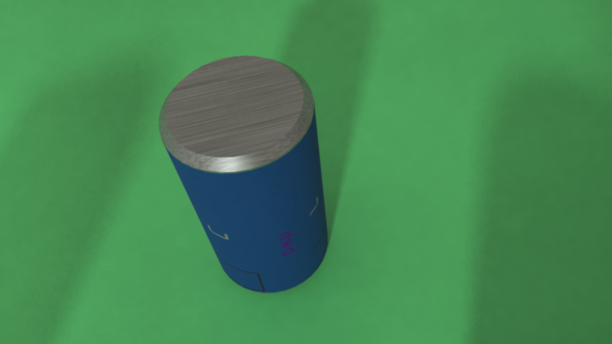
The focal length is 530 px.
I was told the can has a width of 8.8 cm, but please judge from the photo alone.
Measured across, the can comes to 6.3 cm.
